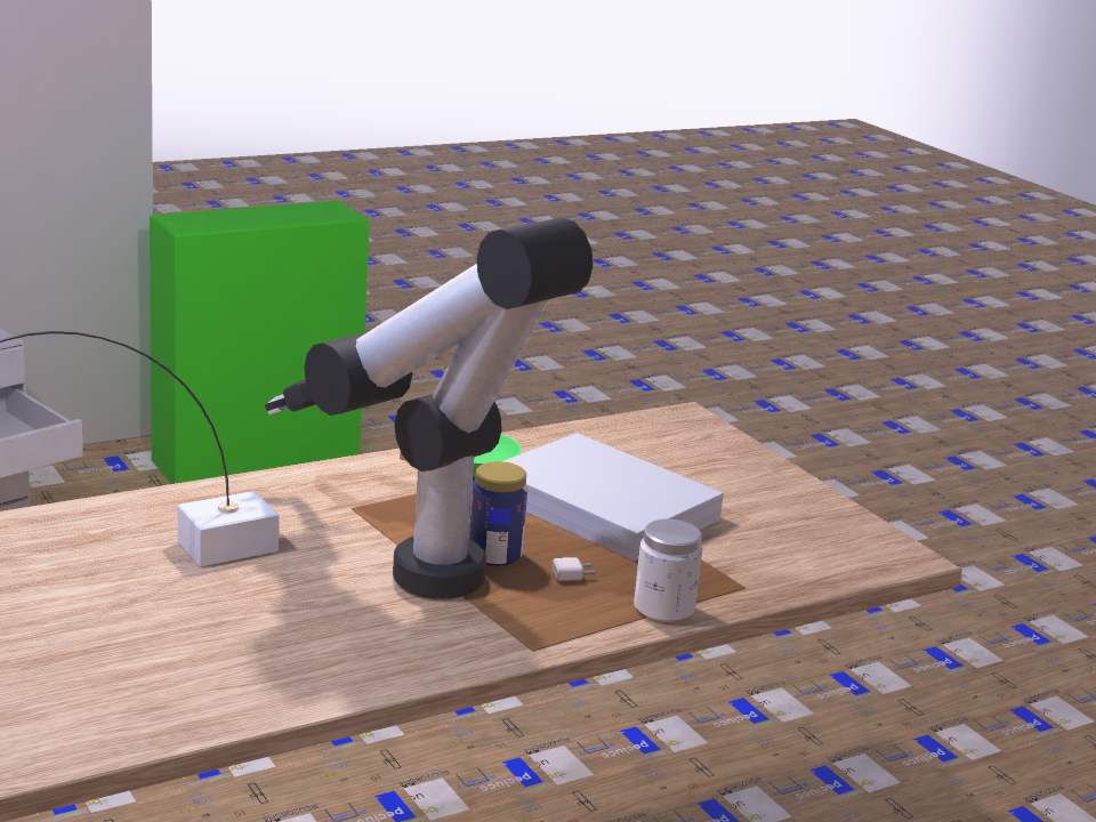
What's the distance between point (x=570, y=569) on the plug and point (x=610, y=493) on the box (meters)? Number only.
0.18
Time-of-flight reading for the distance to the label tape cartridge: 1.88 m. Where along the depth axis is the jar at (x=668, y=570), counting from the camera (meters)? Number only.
1.99
